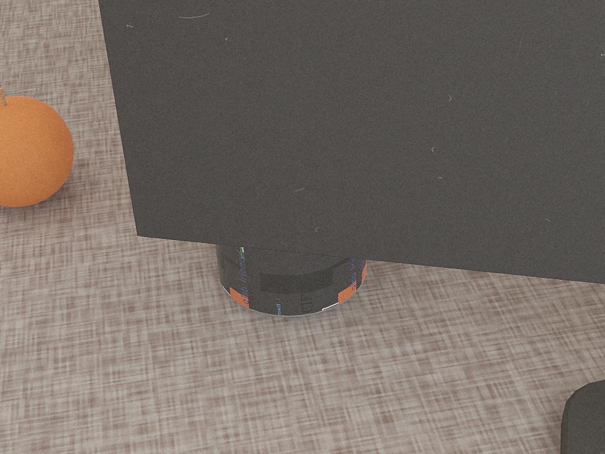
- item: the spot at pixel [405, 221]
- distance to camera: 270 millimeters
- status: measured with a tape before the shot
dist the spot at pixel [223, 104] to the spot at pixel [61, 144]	247 millimeters
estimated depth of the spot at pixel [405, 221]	270 millimeters
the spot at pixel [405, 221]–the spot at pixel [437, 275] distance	186 millimeters
